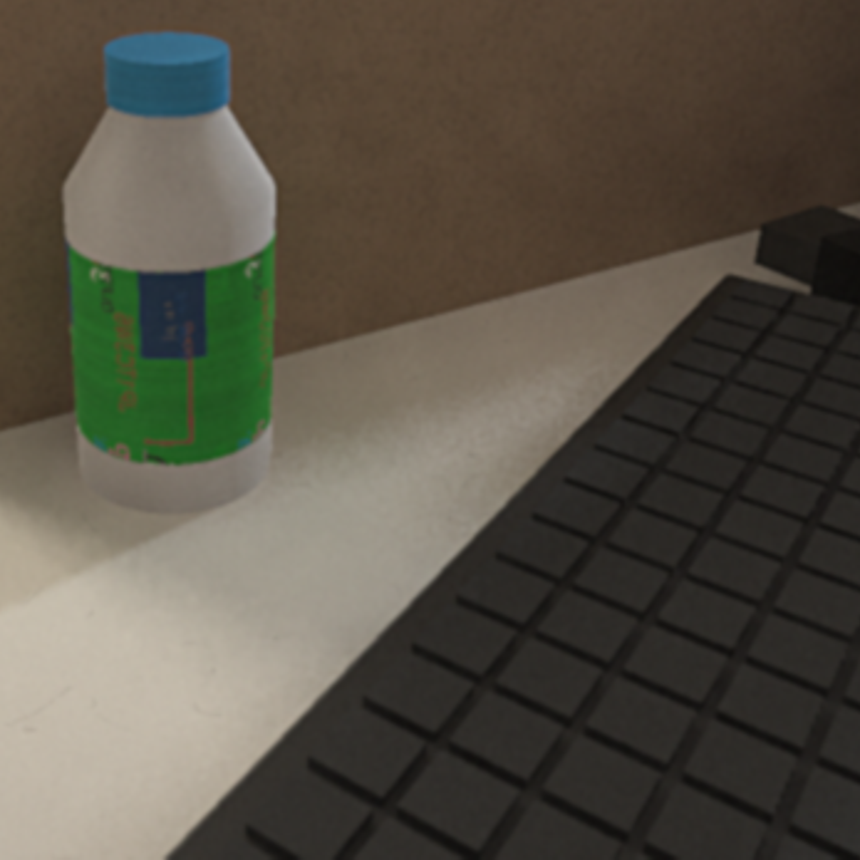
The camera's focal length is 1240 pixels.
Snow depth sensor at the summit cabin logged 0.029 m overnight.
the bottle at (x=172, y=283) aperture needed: 0.051 m.
